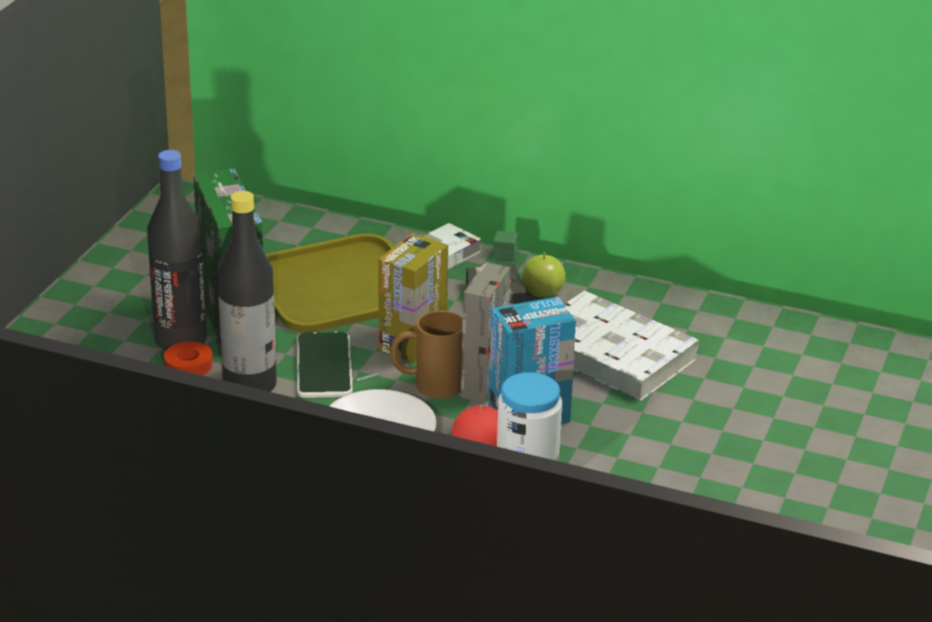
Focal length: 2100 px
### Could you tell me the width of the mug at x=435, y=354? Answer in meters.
0.1 metres

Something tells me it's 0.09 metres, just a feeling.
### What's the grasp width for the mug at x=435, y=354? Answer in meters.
0.1 metres

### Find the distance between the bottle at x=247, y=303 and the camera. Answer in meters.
2.86 metres

